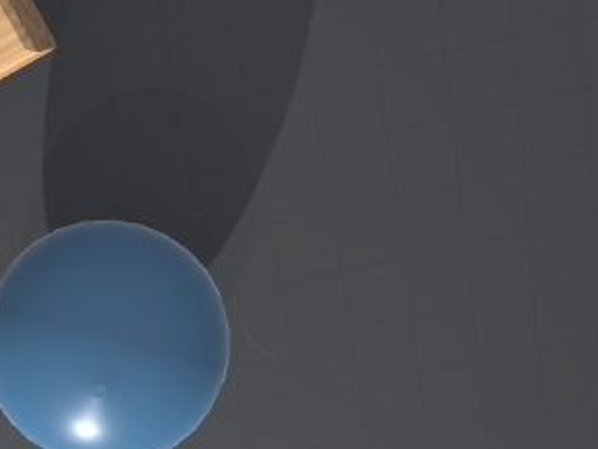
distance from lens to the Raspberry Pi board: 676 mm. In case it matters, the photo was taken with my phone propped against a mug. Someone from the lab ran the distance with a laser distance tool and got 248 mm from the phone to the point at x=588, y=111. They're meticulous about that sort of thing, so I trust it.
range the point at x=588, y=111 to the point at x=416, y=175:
47 mm
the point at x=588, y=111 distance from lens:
248 mm
